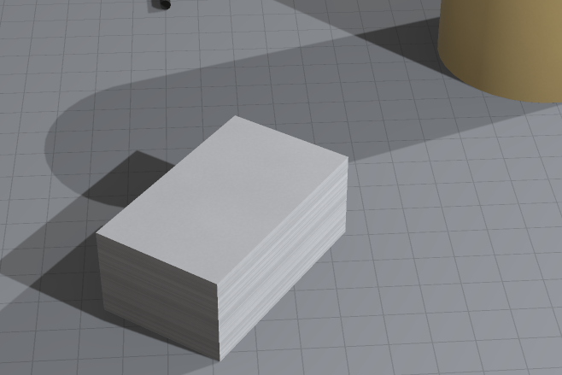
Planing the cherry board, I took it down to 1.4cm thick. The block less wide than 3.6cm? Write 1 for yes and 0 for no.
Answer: 0
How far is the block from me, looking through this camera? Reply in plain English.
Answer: The range from the camera to the block is 36.8cm.
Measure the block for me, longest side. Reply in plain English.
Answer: The true length of the block, not its pixel size, is 7.3cm.
